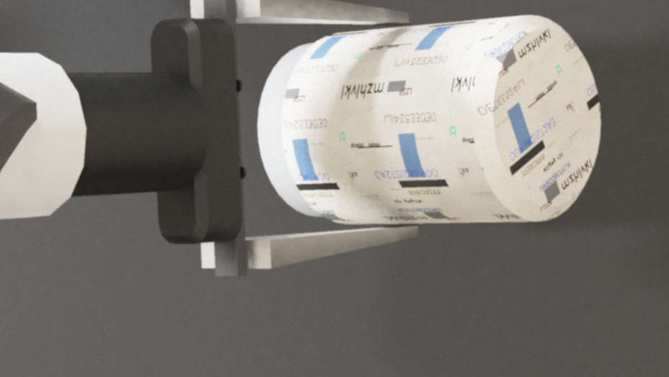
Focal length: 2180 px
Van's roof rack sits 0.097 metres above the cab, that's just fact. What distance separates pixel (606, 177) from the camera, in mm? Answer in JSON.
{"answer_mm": 1074}
